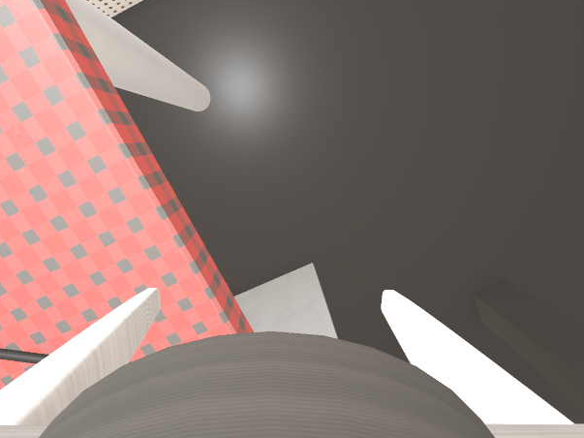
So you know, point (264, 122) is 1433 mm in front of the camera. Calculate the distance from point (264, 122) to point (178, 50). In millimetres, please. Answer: About 489 mm.
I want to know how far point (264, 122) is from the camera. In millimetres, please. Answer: 1433 mm.
